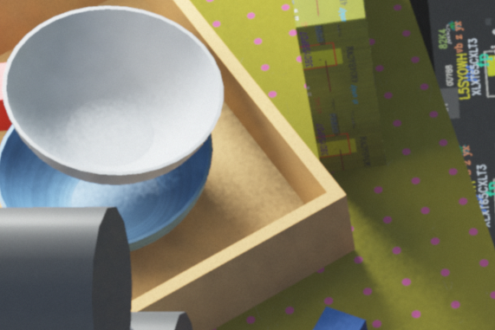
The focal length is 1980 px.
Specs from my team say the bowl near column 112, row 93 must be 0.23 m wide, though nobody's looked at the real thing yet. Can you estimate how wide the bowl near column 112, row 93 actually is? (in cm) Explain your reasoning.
Distance from the camera ≈ 160.9 cm
Edges: (3, 95), (222, 95)
Size in pixels = 222 − 3 = 219 px
Actual size = distance from the camera × size in pixels / focal length = 160.9 × 219 / 1980 = 17.8 cm
